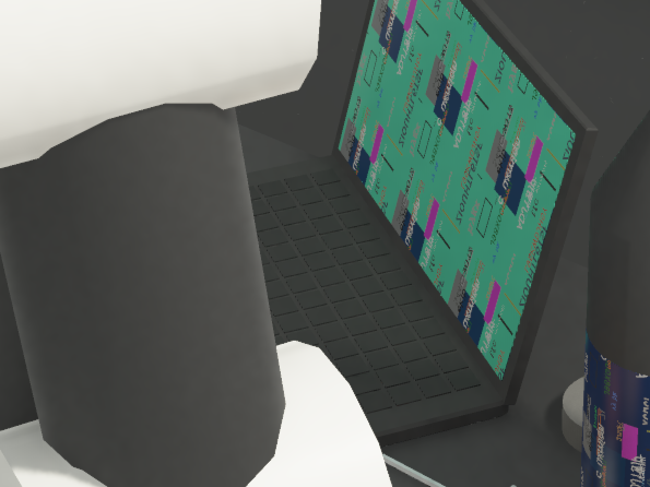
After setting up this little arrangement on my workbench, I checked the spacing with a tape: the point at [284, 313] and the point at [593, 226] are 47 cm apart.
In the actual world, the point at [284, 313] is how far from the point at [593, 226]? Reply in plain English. 47 cm
